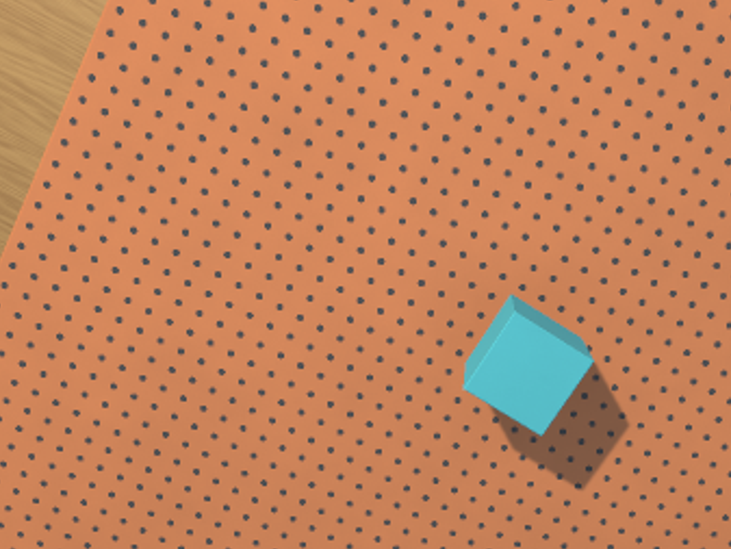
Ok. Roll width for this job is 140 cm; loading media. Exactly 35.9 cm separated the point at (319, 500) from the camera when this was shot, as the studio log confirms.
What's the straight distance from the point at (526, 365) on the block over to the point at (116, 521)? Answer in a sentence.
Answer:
The vector from the point at (526, 365) on the block to the point at (116, 521) has a length of 23.1 cm.
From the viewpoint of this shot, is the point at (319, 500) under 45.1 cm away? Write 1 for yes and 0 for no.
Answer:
1
